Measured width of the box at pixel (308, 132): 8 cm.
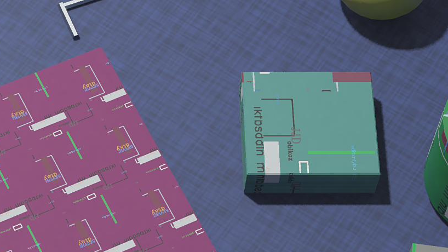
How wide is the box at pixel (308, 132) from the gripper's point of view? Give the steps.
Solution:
Physical size = 8.0 cm (your figure)
There's nothing to calculate: the width is 8.0 cm.
